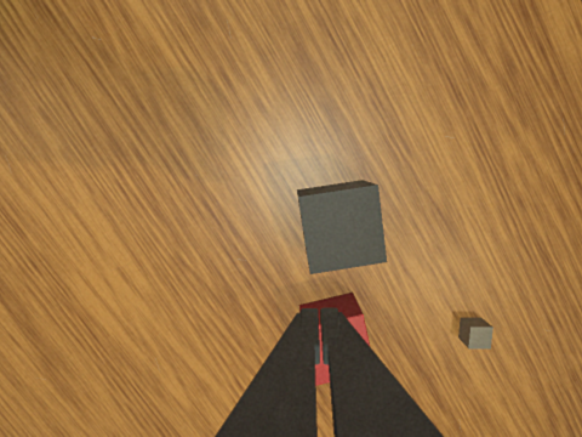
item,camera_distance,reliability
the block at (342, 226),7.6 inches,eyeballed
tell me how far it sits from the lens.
9.4 inches
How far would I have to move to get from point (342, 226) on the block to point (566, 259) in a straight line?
8.1 inches
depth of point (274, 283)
11.8 inches
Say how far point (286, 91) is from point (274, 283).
5.8 inches
